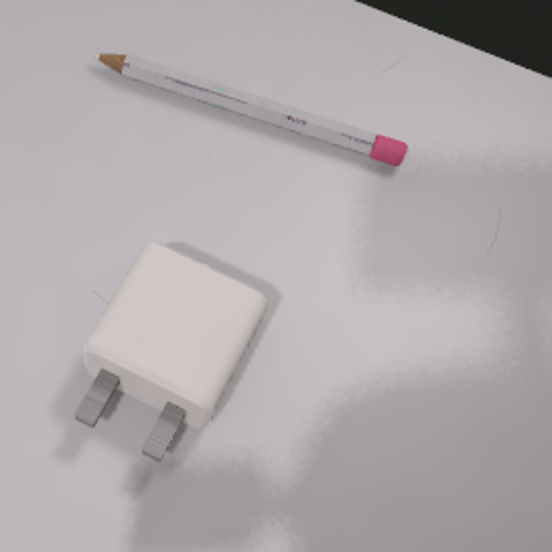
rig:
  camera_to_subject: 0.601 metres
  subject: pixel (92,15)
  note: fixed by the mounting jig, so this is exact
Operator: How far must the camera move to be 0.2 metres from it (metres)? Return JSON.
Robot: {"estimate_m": 0.401}
